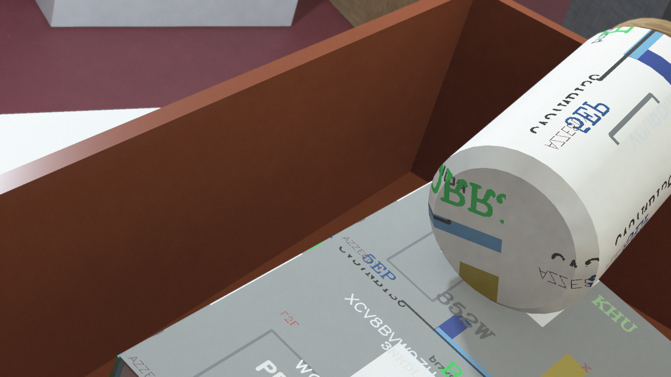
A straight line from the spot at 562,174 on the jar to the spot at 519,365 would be 7.6 cm long.
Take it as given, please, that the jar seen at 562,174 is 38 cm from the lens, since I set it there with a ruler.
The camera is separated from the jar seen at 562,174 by 38 cm.
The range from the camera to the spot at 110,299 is 42.5 cm.
